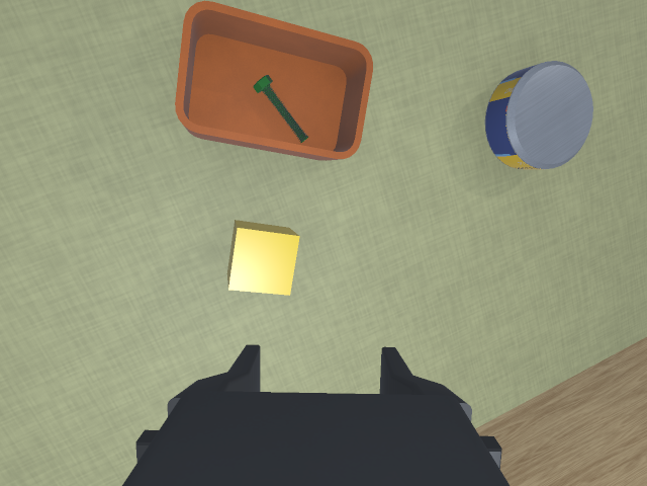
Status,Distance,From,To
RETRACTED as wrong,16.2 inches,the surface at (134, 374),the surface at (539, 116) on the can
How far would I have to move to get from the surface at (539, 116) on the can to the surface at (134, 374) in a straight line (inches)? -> 14.8 inches
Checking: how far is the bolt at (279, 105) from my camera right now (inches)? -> 11.1 inches
